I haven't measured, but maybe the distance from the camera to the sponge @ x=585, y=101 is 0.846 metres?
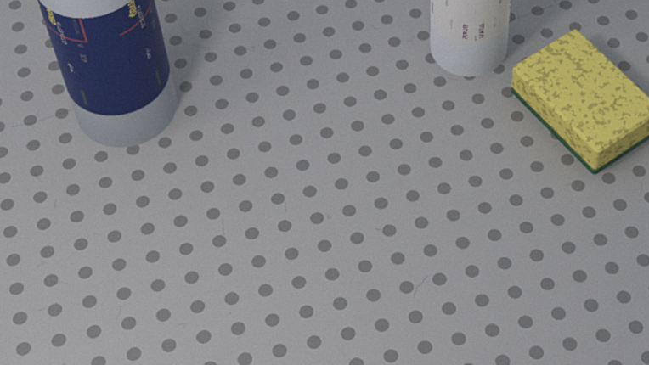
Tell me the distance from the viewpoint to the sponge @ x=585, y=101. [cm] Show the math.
True span: about 6.9 cm
Edges: (551, 133), (617, 68)
Apparent span = sqrt((617 - 551)^2 + (133 - 68)^2) = 93 px
Focal length: about 1420 px
Distance = focal length * true span / apparent span = 1420 * 6.9 / 93 = 105.4 cm
